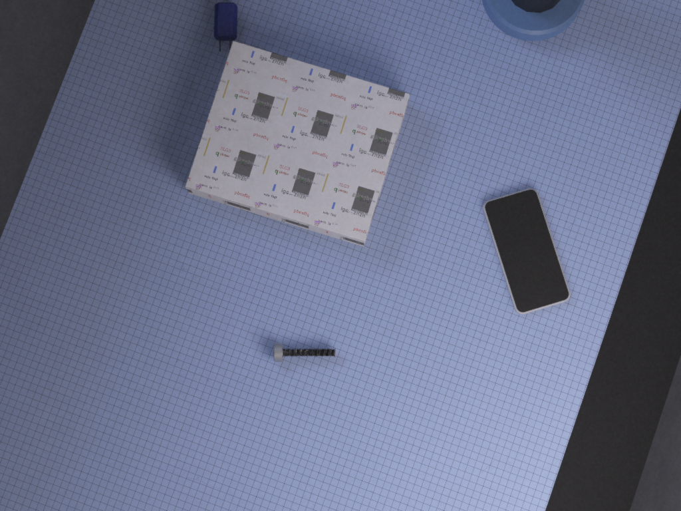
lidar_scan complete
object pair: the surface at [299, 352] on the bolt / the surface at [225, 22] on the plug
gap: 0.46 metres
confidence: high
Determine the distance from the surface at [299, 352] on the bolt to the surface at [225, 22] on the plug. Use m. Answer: It's 0.46 metres.
